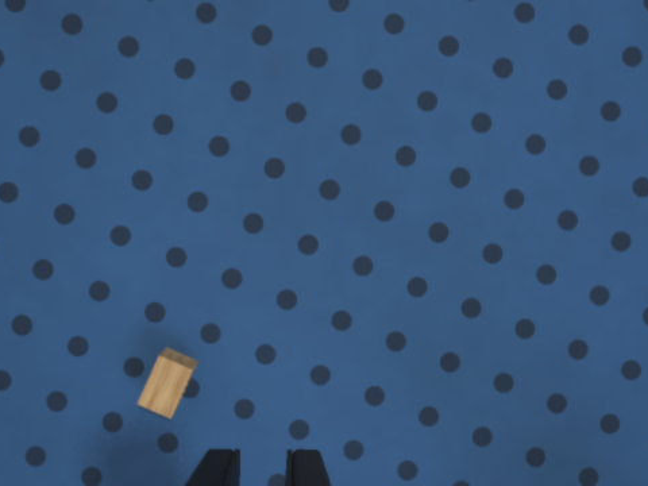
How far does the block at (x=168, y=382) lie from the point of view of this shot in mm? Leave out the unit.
335

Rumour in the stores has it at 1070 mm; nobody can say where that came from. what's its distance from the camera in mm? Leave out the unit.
335

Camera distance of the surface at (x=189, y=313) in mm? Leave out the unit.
358

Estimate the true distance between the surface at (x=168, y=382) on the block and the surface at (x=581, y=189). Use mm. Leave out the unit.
261

